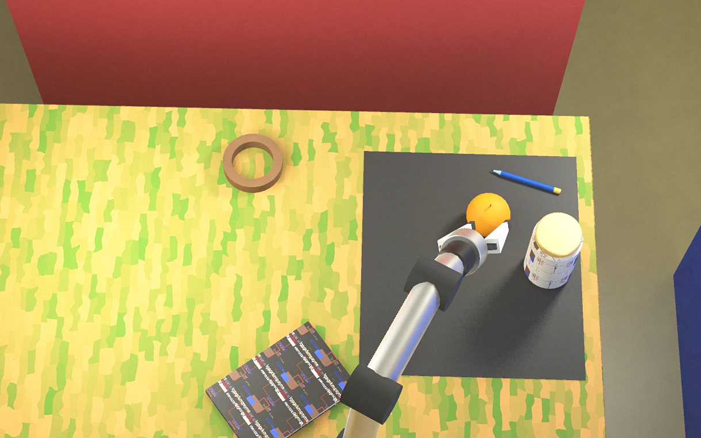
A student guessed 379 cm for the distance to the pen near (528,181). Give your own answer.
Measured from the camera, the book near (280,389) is 252 cm away.
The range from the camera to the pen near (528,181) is 270 cm.
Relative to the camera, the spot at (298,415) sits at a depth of 251 cm.
